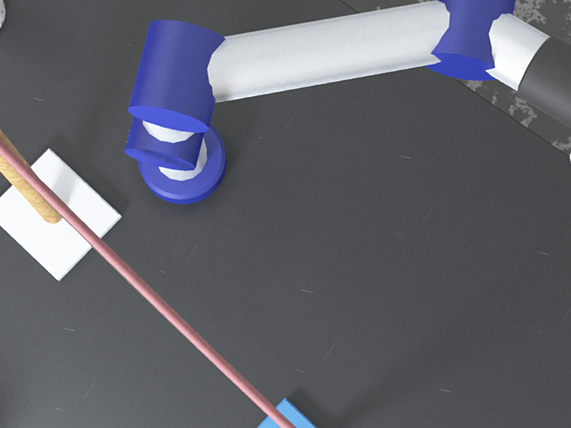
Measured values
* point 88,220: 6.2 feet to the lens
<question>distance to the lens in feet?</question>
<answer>6.2</answer>
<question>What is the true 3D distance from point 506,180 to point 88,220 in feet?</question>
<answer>1.7</answer>
